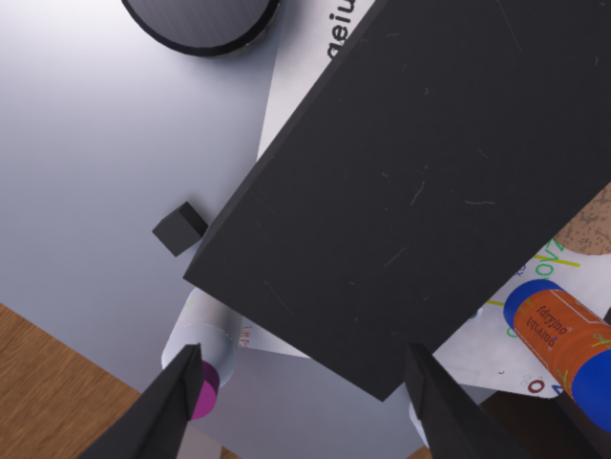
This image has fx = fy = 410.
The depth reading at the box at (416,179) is 7.4 inches.
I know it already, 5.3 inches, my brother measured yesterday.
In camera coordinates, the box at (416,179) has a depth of 5.3 inches.
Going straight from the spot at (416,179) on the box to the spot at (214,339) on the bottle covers 4 inches.
